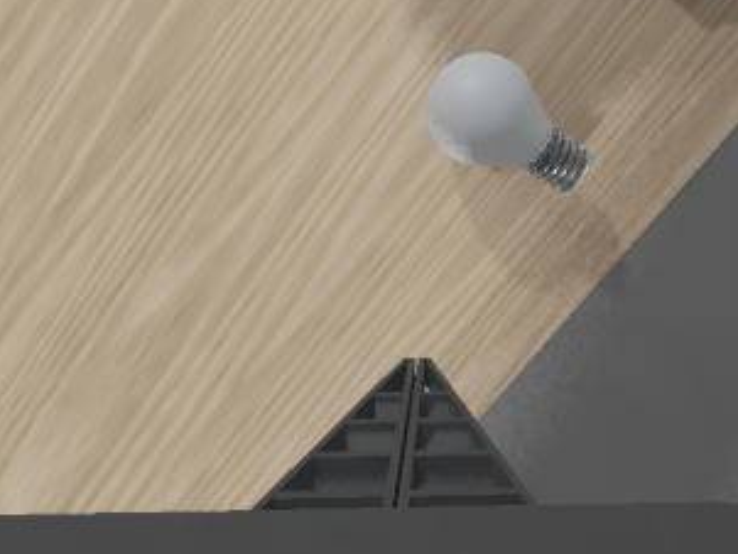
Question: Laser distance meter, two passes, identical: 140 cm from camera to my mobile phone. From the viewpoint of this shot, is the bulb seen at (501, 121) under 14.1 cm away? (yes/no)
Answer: No

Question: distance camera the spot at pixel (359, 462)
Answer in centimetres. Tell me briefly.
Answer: Roughly 11 cm from the viewpoint.

